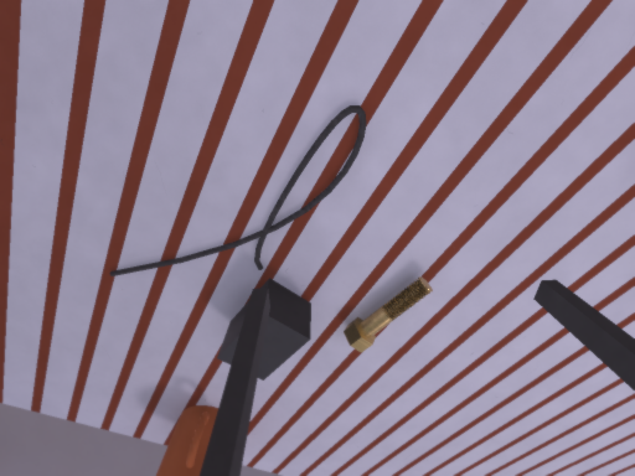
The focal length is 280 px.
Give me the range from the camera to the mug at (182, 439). About 388 mm.
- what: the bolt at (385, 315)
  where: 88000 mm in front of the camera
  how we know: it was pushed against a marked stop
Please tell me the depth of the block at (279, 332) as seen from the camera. About 279 mm.
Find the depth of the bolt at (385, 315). About 308 mm, going by the photo. Is 88000 mm a typo?
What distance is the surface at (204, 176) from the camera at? About 257 mm.
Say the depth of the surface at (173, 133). About 238 mm.
